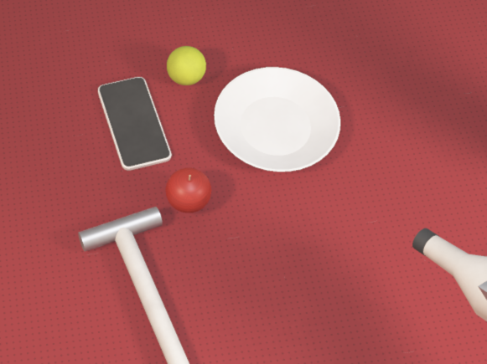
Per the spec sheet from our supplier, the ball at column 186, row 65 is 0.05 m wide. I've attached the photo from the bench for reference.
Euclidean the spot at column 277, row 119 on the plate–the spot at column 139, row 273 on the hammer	0.29 m
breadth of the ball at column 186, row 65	0.05 m
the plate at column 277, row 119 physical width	0.16 m
